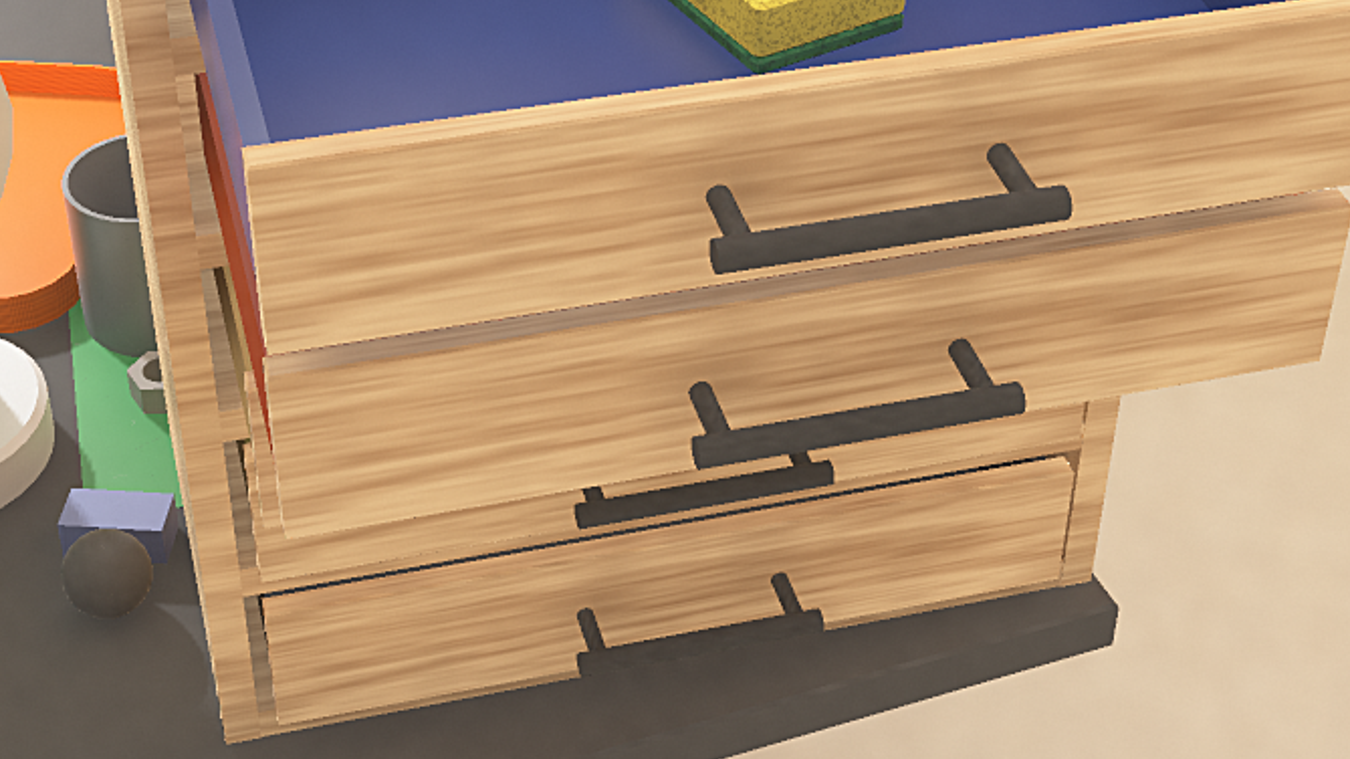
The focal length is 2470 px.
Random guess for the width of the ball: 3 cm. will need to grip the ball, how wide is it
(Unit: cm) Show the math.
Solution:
Depth ≈ 116.1 cm
Endpoints: (74, 605), (138, 541)
Span in the image = √((138 - 74)² + (605 - 541)²) = 91 px
Real span = depth · span in the image / focal length = 116.1 · 91 / 2470 = 4.3 cm
